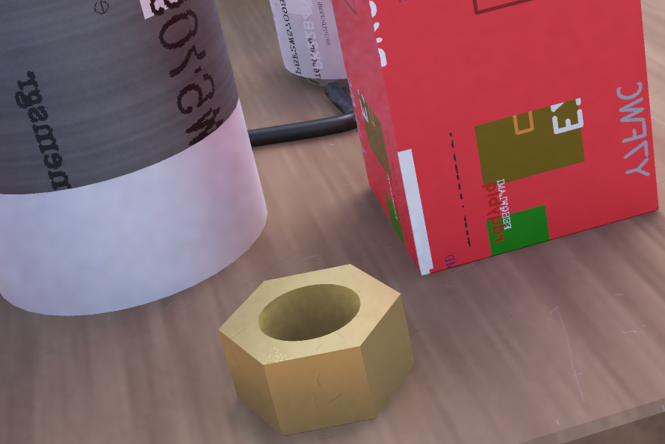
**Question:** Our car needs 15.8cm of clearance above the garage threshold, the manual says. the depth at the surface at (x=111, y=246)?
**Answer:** 34.9cm

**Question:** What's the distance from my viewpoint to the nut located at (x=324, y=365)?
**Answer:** 28cm

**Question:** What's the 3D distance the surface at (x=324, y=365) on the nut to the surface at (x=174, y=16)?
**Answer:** 11.3cm

